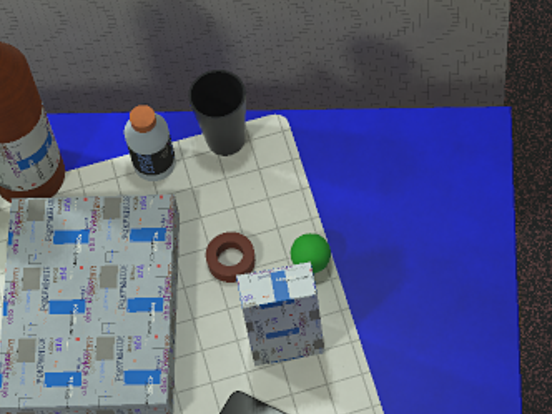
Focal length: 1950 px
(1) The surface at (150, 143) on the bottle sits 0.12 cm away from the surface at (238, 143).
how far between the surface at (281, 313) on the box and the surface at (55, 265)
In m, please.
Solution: 0.3 m.
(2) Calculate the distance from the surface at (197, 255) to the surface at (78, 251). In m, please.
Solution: 0.14 m.
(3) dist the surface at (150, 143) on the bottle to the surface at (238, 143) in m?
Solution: That 0.12 cm doesn't fit this picture. I'd estimate 0.12 m.
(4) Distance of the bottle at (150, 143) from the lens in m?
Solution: 2.31 m.
